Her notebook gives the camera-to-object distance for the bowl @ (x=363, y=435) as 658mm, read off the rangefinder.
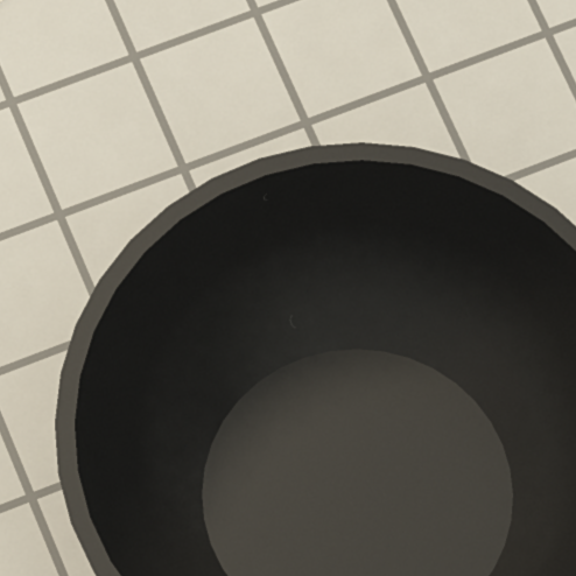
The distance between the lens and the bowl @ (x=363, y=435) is 658mm.
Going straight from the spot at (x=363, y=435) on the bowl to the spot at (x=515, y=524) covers 28mm.
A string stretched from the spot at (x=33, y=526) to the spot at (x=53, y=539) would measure 4mm.
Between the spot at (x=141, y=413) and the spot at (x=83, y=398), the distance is 20mm.
